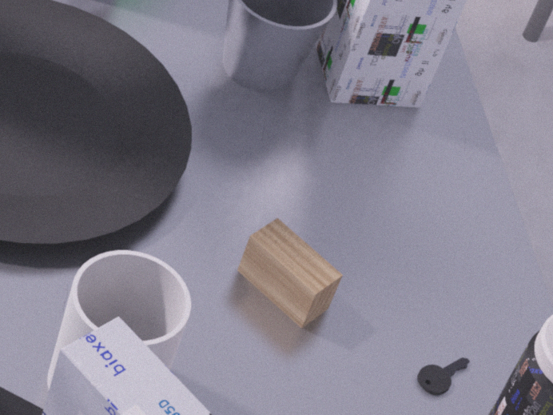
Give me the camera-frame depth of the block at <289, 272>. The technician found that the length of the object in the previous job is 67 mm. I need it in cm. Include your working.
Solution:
Actual size ≈ 7.1 cm
Opposite edges: (249, 236), (328, 307)
Size in the image = √((328 - 249)² + (307 - 236)²) = 106 px
Focal length ≈ 1770 px
Depth = focal length · actual size / size in the image = 1770 · 7.1 / 106 = 118.6 cm
